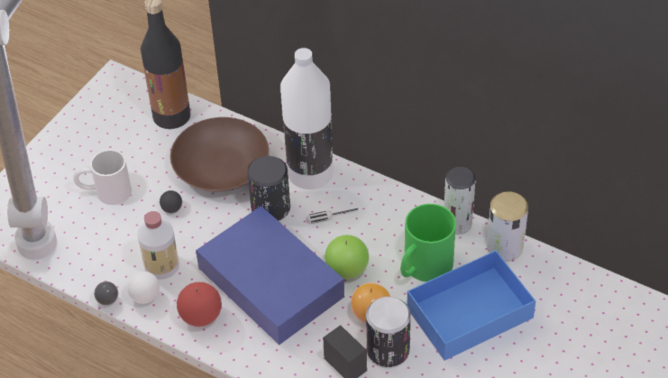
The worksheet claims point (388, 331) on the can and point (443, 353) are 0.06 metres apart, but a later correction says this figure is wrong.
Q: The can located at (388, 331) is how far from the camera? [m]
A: Roughly 2.32 metres.
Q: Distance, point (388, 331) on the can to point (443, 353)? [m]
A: Roughly 0.13 metres.
